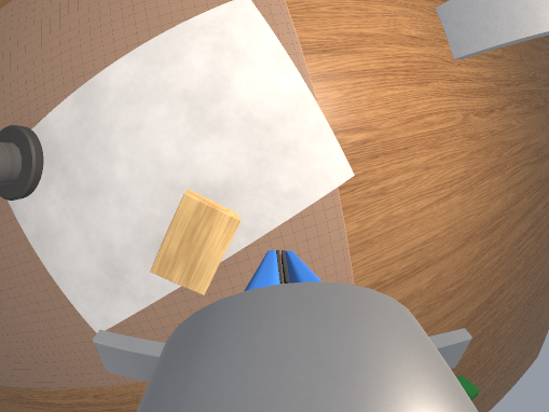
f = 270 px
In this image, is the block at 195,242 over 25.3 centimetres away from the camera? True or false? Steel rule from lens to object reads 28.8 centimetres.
true
